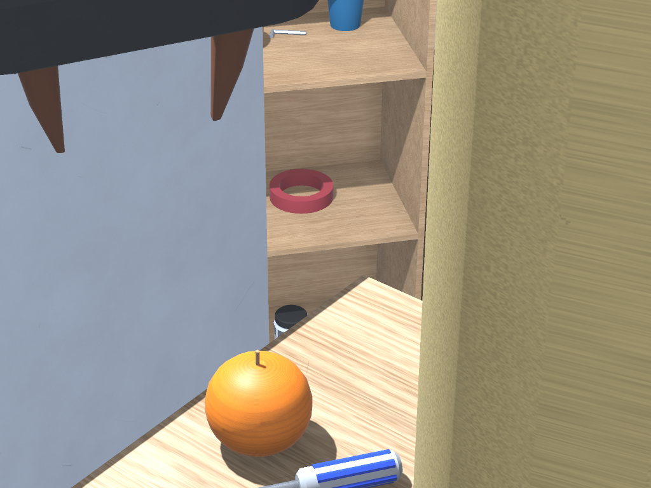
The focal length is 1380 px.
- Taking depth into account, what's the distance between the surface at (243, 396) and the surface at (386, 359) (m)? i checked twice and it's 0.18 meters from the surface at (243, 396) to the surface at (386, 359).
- 0.18 meters
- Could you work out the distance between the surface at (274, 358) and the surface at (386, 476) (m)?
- 0.119 meters
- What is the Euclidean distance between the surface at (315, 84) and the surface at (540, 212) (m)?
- I get 2.274 meters.
